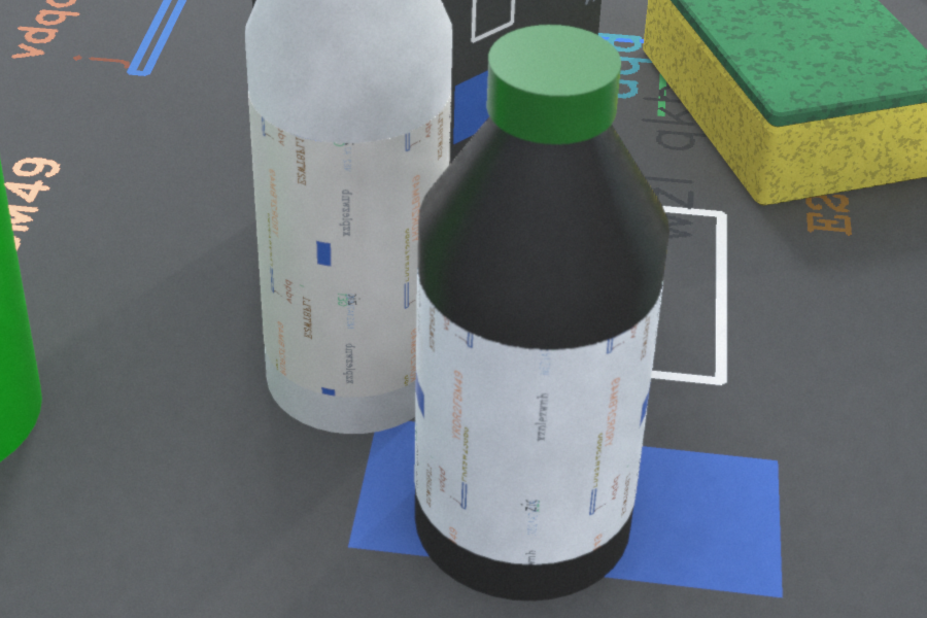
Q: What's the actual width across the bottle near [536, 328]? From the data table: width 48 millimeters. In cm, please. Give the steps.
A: Physical span = 4.8 cm (from the question)
So the width is 4.8 cm.
